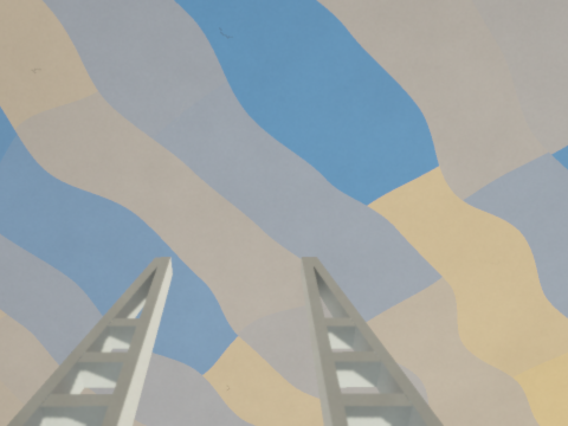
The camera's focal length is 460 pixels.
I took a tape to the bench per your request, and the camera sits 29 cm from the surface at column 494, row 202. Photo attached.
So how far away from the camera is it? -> 29 cm.
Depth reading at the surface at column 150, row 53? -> Approx. 23.7 cm.
